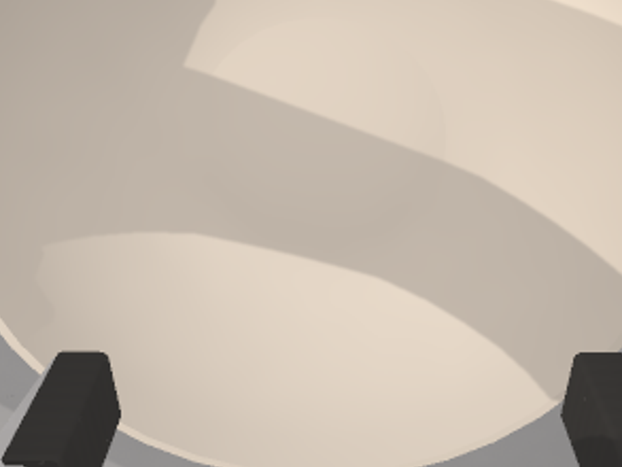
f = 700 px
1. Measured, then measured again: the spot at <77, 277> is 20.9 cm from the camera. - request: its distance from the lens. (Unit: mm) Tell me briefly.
The scene depth at the spot at <77, 277> is 209 mm.
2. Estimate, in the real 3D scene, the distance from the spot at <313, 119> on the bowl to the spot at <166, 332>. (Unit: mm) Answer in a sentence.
As the crow flies, the spot at <313, 119> on the bowl to the spot at <166, 332> is 82 mm.
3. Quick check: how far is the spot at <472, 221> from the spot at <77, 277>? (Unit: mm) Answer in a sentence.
Between the spot at <472, 221> and the spot at <77, 277>, the distance is 122 mm.
